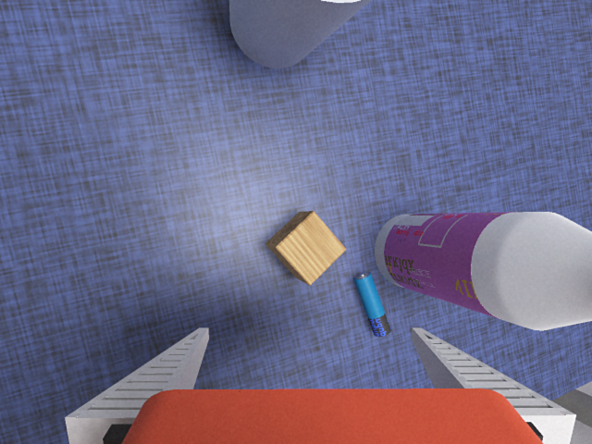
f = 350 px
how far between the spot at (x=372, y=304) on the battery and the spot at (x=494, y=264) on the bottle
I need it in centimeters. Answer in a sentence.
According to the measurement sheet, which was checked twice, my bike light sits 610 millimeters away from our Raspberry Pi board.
My estimate is 11.4 cm.
